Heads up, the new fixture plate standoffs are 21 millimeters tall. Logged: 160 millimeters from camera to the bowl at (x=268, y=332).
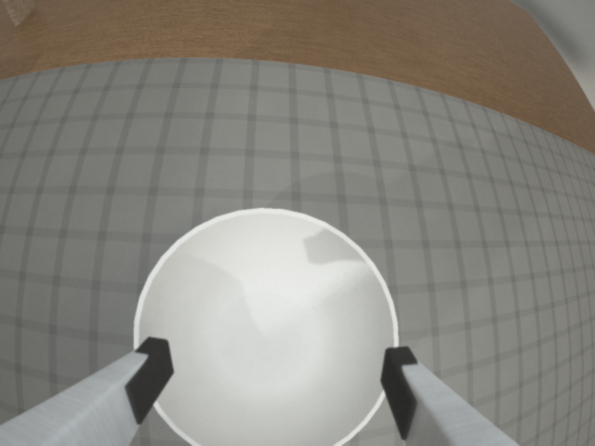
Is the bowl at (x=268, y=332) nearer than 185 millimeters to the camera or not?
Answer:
yes
